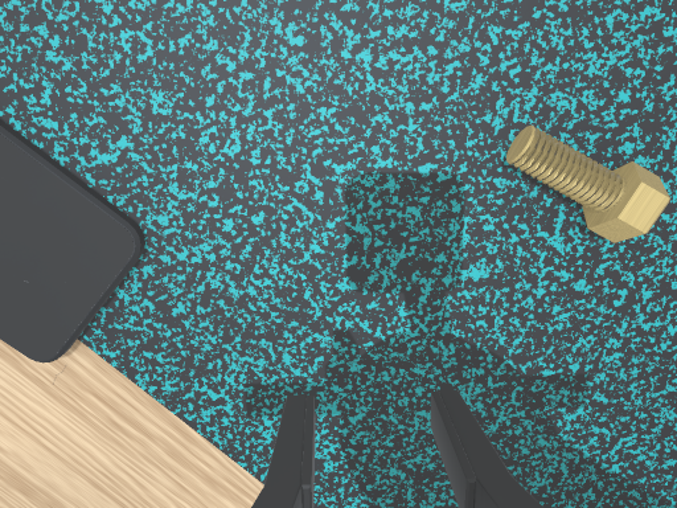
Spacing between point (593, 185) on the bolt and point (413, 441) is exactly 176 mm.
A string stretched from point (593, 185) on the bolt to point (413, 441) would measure 176 mm.
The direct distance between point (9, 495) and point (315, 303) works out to 232 mm.
